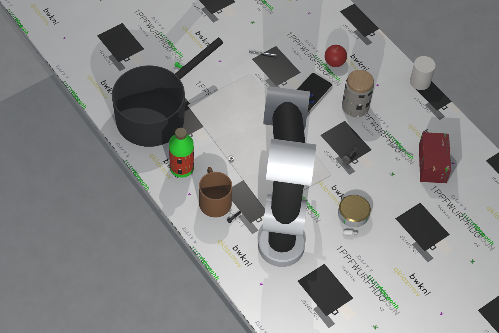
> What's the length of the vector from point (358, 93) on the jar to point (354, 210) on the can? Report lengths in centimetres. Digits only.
34
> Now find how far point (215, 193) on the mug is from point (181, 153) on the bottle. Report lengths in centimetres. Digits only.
15
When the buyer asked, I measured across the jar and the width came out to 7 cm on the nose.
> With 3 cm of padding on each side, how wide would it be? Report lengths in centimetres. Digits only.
13
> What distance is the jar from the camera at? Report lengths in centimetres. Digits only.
276
